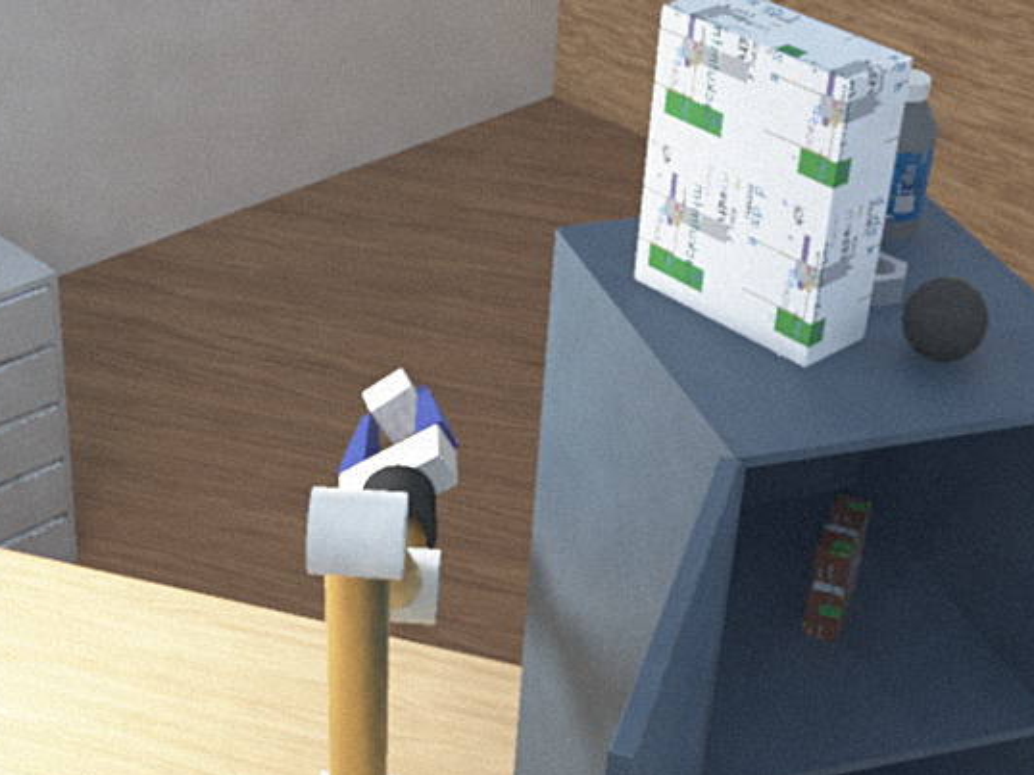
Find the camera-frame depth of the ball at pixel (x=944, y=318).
135 centimeters
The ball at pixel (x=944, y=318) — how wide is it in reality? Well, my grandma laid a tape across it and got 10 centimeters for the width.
10 centimeters
